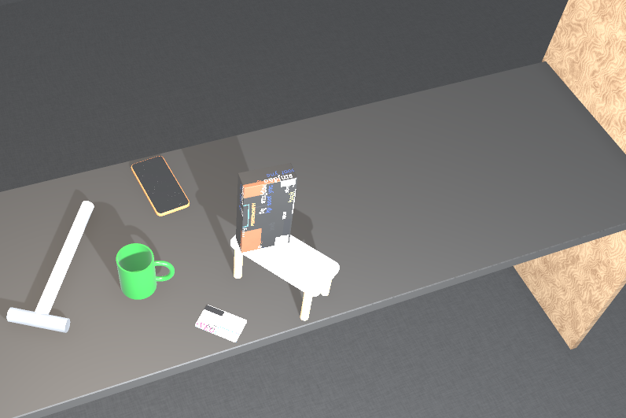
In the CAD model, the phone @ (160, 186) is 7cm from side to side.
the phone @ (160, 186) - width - 7cm
